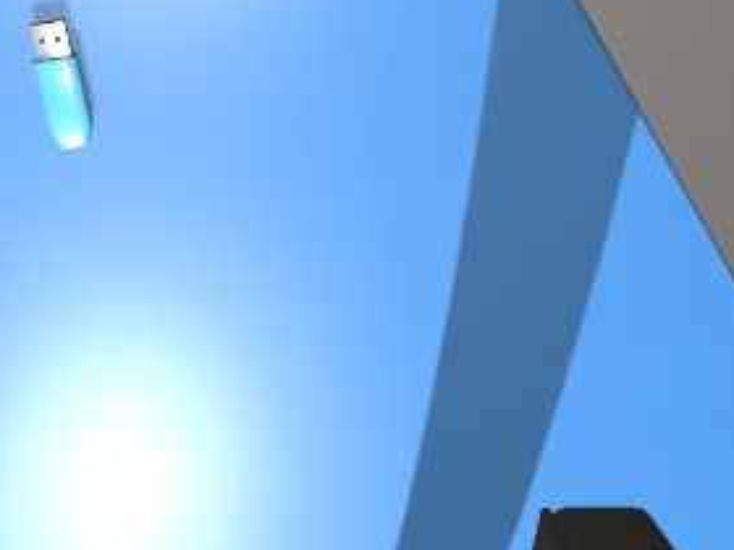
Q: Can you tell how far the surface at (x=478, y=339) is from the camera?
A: Somewhere near 39 cm.
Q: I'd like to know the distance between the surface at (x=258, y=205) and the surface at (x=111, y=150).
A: roughly 5.9 cm
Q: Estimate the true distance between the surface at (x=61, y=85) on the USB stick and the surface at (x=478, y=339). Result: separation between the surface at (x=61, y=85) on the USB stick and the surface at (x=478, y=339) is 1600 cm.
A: It looks closer to 19.5 cm, so I'd double-check that 1600 cm.
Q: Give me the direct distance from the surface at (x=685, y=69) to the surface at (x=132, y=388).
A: The distance is about 98.8 cm.
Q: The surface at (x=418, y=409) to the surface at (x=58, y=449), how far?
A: Just about 15.2 cm.
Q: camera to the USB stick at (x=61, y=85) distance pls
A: About 30.3 cm.
